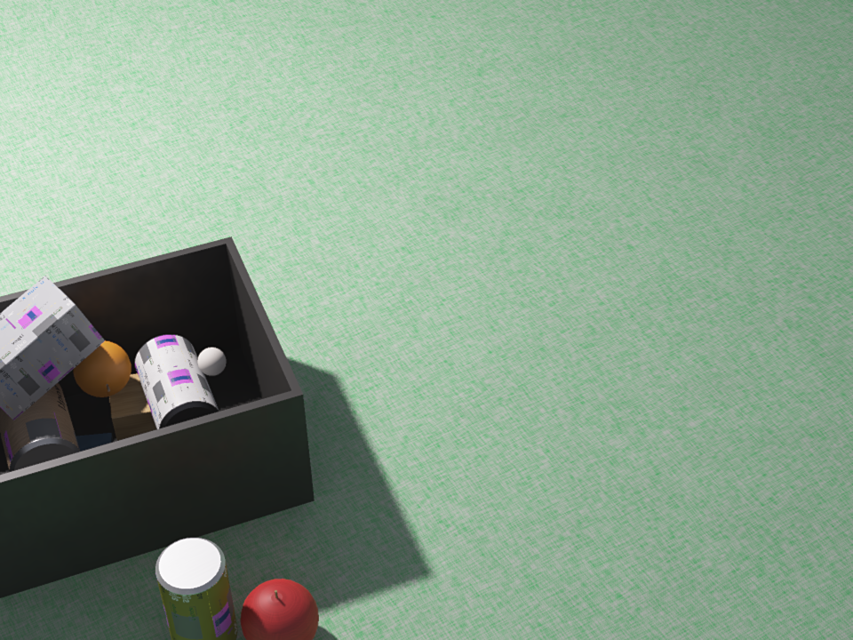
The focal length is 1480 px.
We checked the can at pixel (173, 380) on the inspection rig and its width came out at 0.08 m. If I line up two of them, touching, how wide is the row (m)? That would be 0.16 m.
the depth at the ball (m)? The camera is 1.98 m from the ball.
